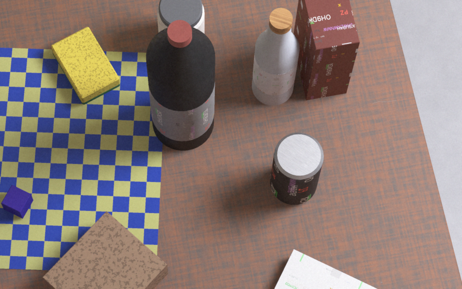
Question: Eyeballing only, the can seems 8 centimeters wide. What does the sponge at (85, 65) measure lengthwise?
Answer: Approx. 10 centimeters

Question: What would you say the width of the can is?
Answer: Approx. 6 centimeters

